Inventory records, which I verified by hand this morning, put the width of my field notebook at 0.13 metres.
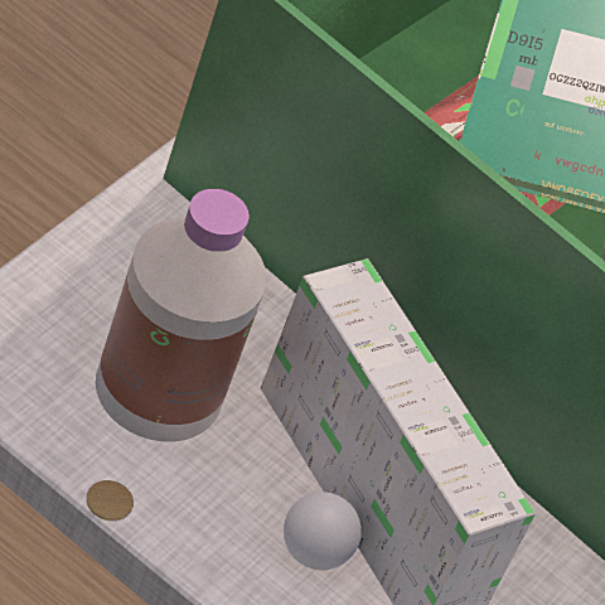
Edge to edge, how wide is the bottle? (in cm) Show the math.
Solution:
Distance from the camera ~ 147.5 cm
Edges: (121, 293), (247, 334)
Size in the image = sqrt((247 - 121)**2 + (334 - 293)**2) = 133 px
Focal length ~ 2910 px
Real size = distance from the camera * size in the image / focal length = 147.5 * 133 / 2910 = 6.7 cm
